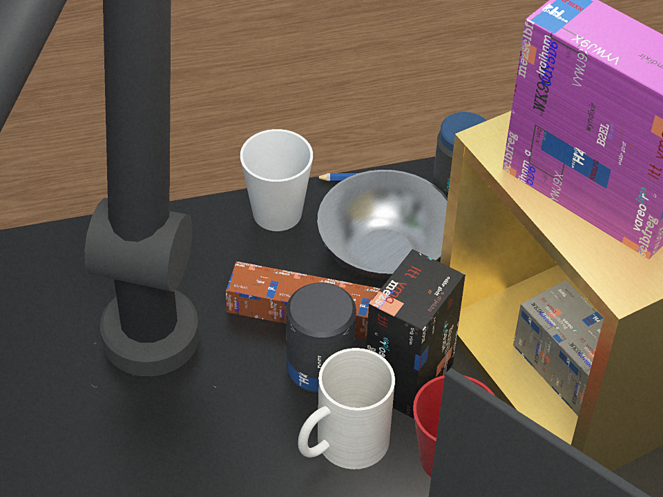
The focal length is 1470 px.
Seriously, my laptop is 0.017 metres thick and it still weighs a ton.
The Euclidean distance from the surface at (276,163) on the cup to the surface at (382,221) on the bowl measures 0.15 metres.
